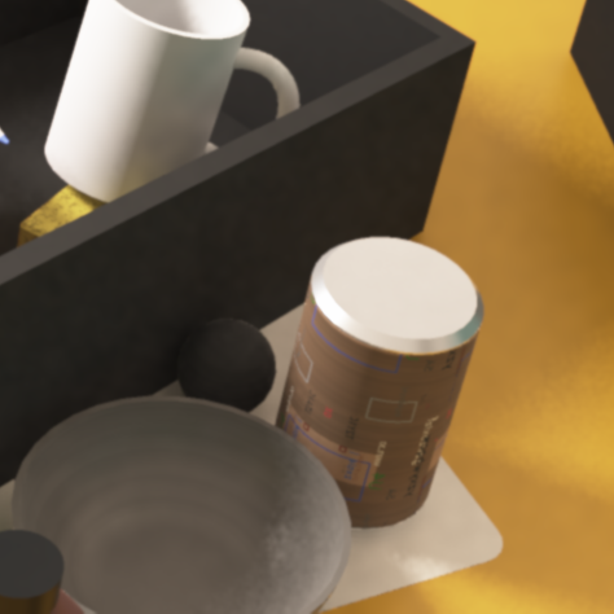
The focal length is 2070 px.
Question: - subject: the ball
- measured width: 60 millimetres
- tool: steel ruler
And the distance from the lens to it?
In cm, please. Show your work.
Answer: True size ≈ 6.0 cm (given)
Edge pixels: (180, 350), (274, 374)
Apparent size = √((274 - 180)² + (374 - 350)²) = 97 px
Depth = focal length × true size / apparent size = 2070 × 6.0 / 97 = 128.0 cm
